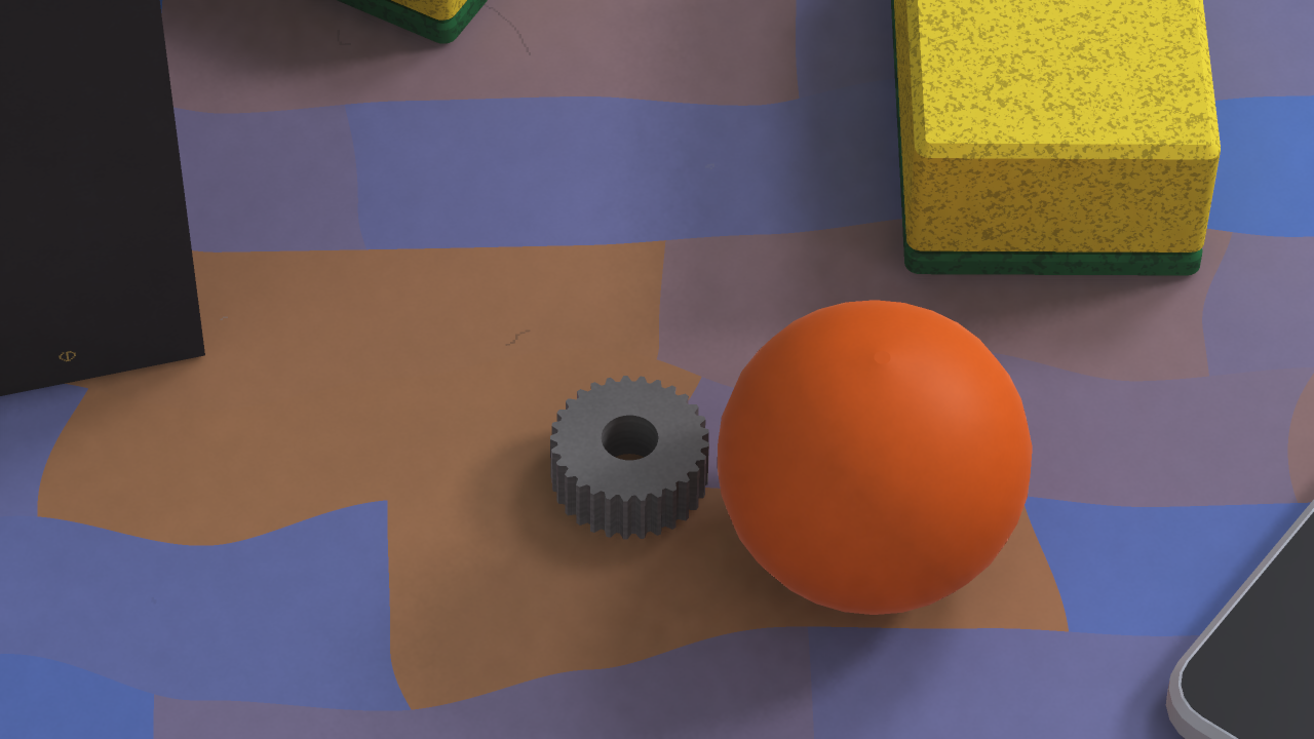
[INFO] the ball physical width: 0.056 m
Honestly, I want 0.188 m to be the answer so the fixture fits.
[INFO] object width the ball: 0.056 m
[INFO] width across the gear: 0.029 m
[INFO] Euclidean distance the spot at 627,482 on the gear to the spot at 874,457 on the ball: 0.063 m
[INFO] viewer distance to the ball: 0.686 m
